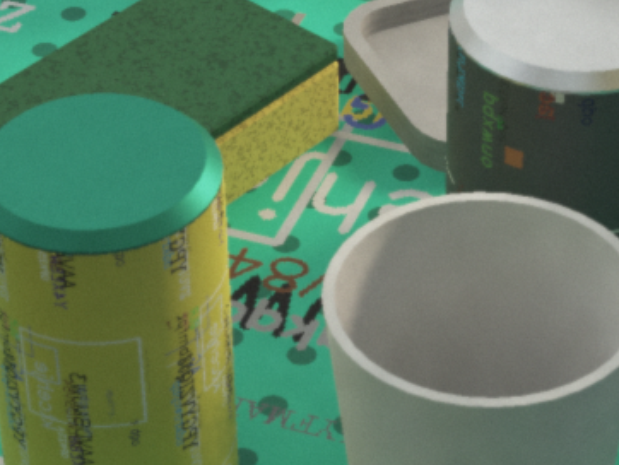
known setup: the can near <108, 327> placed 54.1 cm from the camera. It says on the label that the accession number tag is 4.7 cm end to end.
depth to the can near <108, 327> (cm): 54.1
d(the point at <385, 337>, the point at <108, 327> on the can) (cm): 6.2
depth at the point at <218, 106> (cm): 68.4
